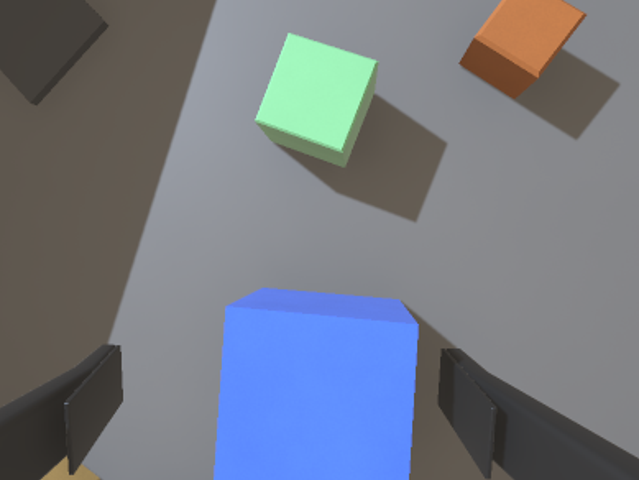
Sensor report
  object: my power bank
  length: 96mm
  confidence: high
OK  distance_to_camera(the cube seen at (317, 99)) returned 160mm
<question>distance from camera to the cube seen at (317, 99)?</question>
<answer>160mm</answer>
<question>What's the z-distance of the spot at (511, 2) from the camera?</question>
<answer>about 163mm</answer>
